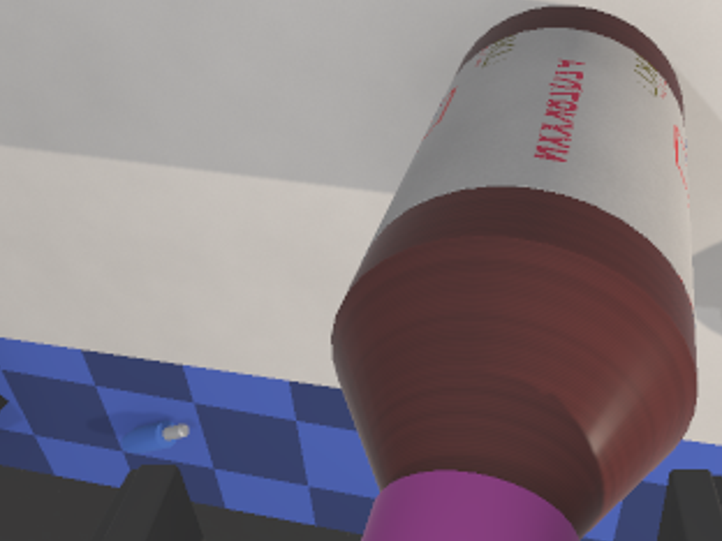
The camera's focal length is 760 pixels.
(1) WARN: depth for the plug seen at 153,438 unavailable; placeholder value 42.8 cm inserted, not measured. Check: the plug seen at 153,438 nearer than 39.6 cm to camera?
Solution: Yes.
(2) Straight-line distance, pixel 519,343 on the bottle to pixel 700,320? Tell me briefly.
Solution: approx 14.7 cm
